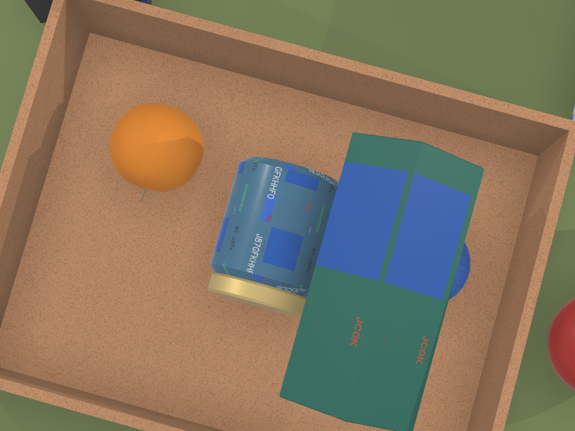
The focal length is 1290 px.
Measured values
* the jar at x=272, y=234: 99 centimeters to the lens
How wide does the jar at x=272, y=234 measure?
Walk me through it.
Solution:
Distance from the camera = 99.0 cm (as stated)
Edge pixels: (222, 220), (320, 247)
Size in pixels = √((320 − 222)² + (247 − 220)²) = 102 px
Actual size = distance from the camera × size in pixels ÷ focal length = 99.0 × 102 ÷ 1290 = 7.8 cm
